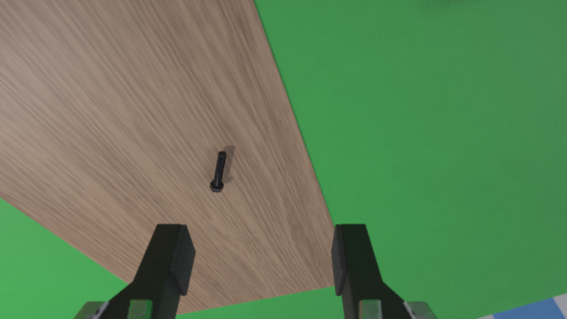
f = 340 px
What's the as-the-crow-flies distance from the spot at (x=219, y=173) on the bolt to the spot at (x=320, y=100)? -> 3.6in
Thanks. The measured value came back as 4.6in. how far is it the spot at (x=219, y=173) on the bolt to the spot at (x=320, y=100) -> 4.6in
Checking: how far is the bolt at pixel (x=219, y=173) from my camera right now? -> 12.6in
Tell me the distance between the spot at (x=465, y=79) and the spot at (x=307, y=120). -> 5.1in
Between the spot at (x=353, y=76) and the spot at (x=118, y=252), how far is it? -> 14.1in
